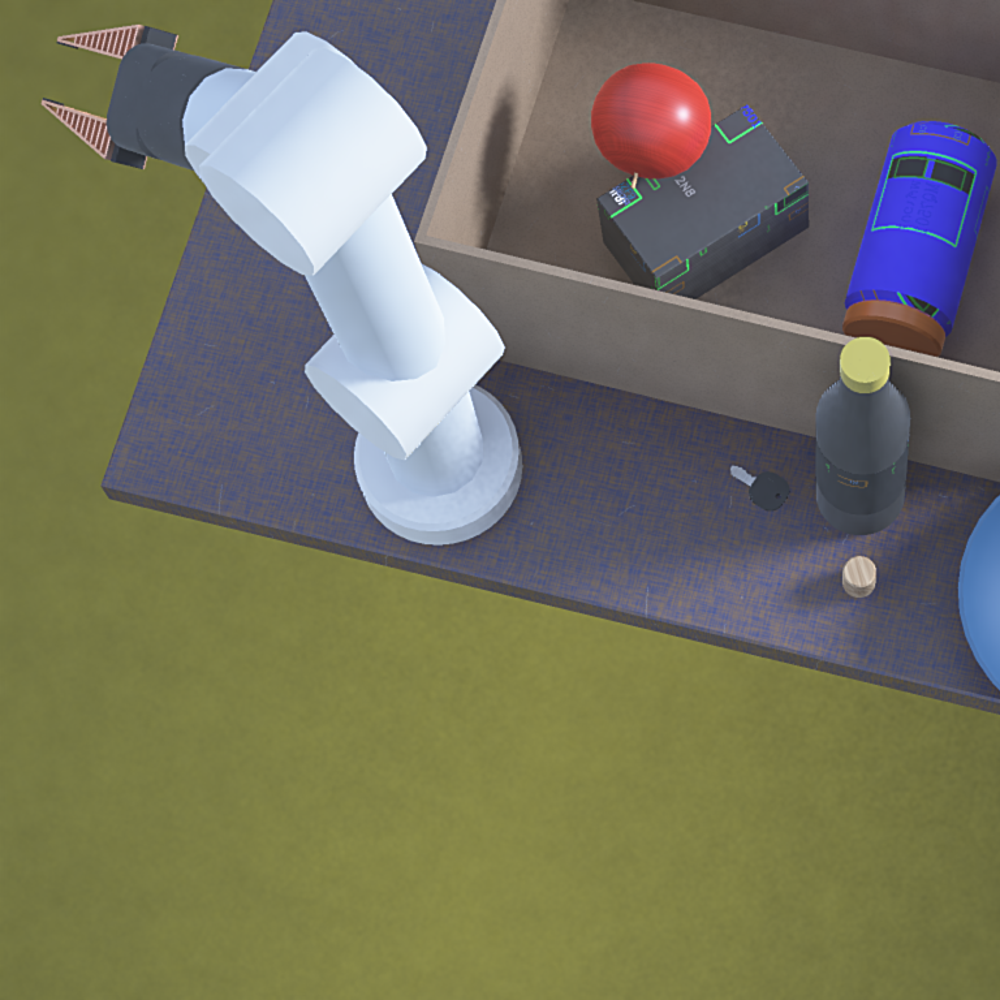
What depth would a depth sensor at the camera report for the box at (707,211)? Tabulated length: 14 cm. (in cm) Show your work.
Physical span ~ 14.0 cm (given)
Opposite edges: (620, 265), (788, 158)
Span in the image = sqrt((788 - 620)**2 + (265 - 158)**2) = 199 px
Focal length ~ 2960 px
Distance from the camera = focal length * physical span / span in the image = 2960 * 14.0 / 199 = 208.2 cm
